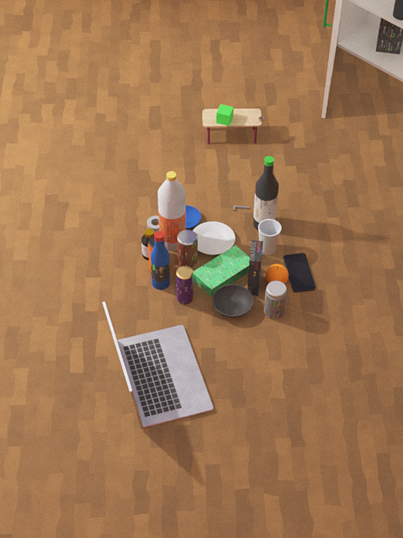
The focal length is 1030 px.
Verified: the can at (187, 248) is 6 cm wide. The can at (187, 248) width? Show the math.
Physical span = 6.0 cm (from the question)
There's nothing to calculate: the width is 6.0 cm.
